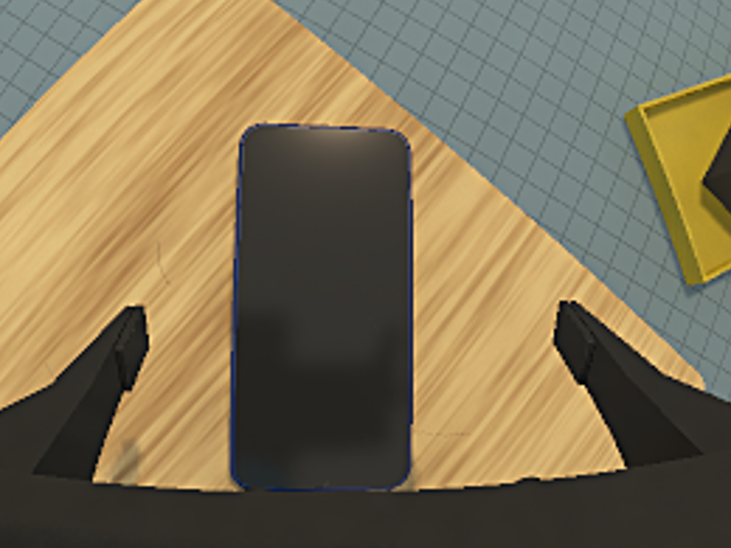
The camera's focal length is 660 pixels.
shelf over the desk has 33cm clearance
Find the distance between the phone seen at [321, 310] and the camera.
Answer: Approx. 25.7cm
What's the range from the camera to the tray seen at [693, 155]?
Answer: Approx. 30.3cm
